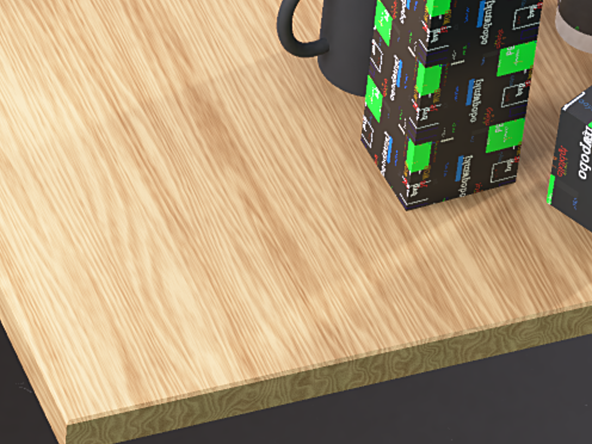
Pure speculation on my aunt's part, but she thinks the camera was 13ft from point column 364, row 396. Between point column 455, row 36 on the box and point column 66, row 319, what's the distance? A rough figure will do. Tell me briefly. Roughly 1ft.
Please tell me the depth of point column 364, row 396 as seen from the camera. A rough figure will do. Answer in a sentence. Point column 364, row 396 sits about 15ft away.
